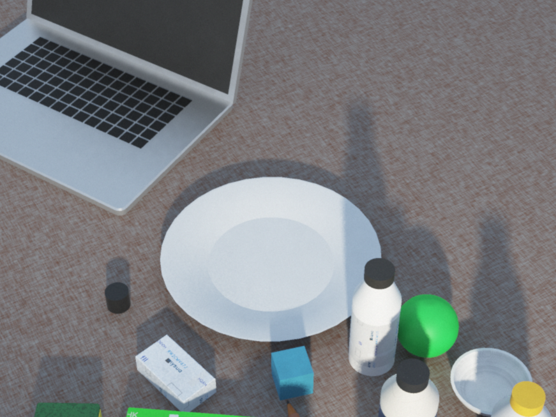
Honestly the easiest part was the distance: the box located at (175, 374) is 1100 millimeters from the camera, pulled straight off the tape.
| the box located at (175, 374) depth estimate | 1100 millimeters |
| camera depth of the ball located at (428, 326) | 1099 millimeters |
